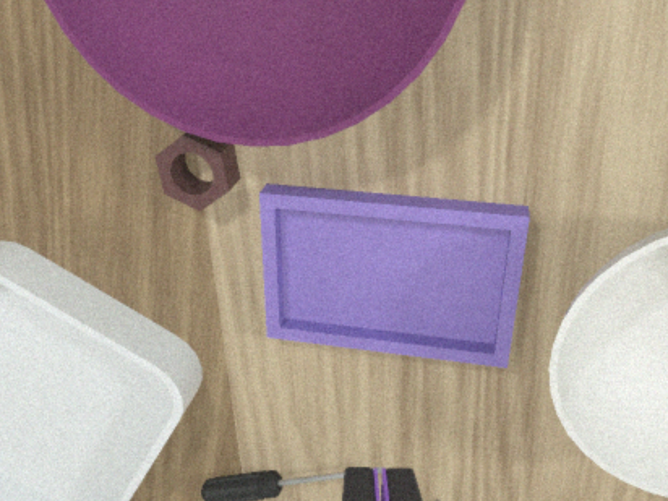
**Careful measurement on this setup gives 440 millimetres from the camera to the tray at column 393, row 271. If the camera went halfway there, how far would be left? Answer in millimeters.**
220

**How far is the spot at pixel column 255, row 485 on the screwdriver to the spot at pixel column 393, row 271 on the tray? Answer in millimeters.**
222

